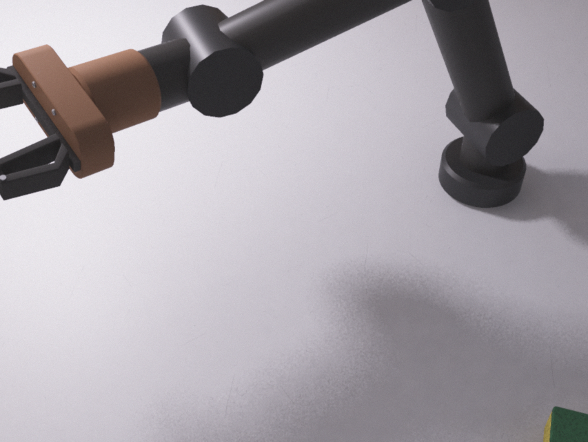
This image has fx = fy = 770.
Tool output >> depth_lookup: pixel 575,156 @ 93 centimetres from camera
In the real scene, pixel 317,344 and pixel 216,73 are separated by 27 centimetres, point to point.
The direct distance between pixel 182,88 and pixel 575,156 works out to 51 centimetres.
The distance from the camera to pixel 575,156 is 93 centimetres.
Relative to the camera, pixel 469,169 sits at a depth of 86 centimetres.
